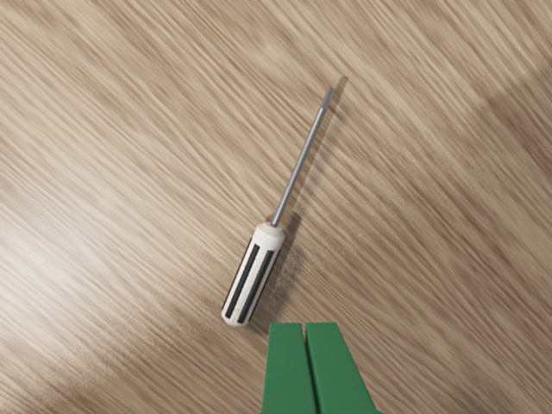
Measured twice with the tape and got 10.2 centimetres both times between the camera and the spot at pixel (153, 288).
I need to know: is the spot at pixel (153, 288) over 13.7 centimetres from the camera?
no
